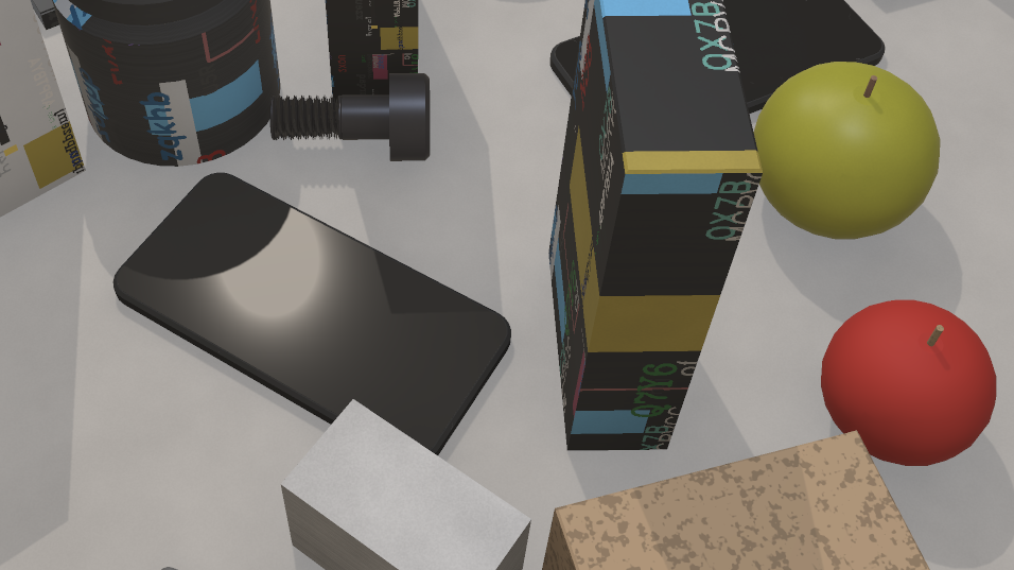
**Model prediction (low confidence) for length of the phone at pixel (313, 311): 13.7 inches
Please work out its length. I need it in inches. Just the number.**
5.9

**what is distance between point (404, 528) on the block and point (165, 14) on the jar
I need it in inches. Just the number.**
8.3

